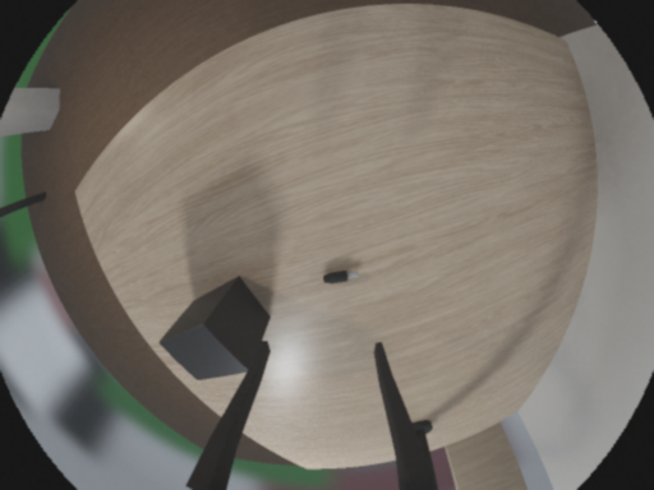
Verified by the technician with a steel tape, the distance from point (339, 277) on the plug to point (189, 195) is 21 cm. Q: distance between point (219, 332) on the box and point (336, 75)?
Around 28.9 cm.

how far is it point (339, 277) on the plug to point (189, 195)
21 cm.

